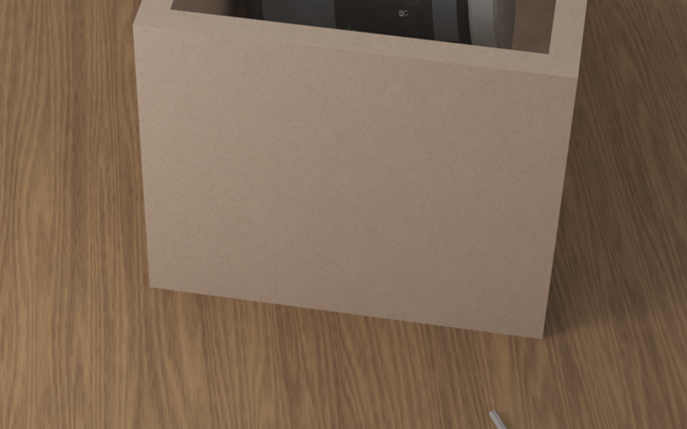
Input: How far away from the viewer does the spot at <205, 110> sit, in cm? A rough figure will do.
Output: ~93 centimeters
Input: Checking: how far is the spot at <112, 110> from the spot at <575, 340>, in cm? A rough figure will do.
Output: ~30 centimeters
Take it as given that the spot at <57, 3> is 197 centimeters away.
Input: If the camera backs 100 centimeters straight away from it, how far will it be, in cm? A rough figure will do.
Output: 297 centimeters
